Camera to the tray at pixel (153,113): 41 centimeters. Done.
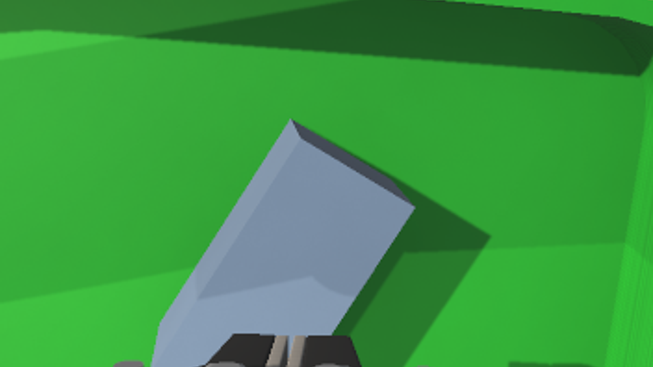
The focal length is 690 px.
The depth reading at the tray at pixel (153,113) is 41 centimeters.
